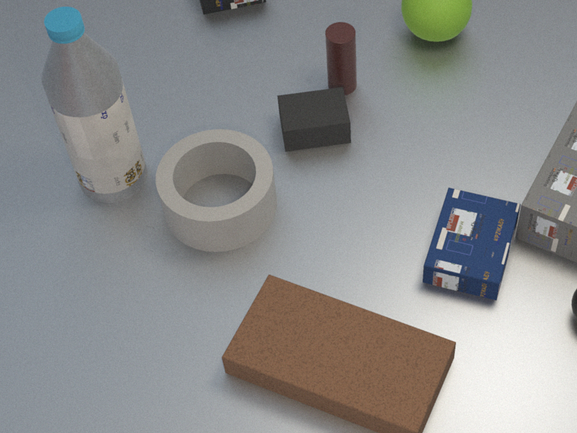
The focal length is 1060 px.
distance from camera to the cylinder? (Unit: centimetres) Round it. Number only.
104

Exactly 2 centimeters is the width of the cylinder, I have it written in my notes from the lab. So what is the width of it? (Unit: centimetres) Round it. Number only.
2

